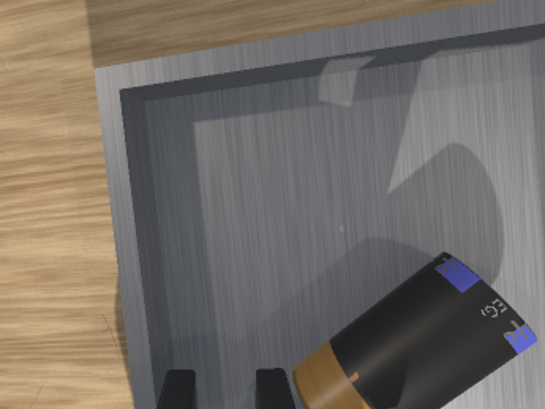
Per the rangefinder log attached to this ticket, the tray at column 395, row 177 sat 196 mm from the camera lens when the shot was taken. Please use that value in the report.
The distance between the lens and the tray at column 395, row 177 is 196 mm.
